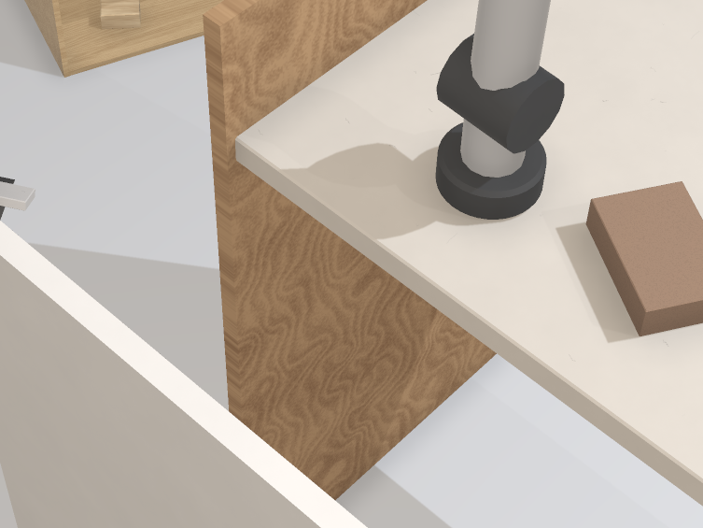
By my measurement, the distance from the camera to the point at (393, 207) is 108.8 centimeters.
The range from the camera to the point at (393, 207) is 108.8 centimeters.
